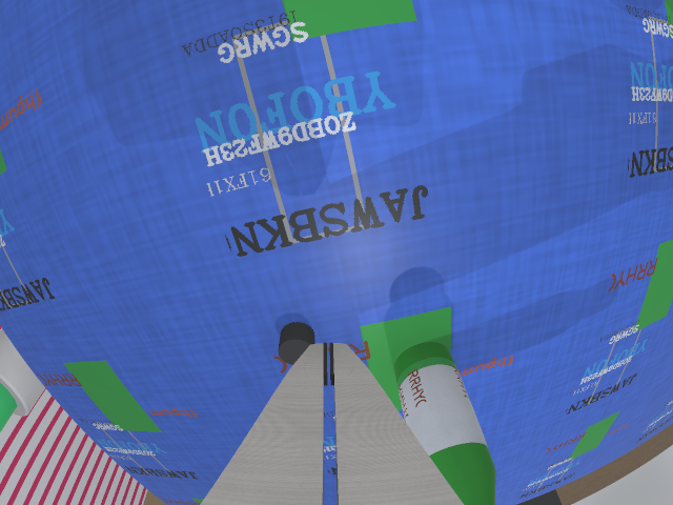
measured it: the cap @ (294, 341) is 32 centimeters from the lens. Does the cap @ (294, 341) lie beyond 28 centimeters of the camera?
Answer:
yes
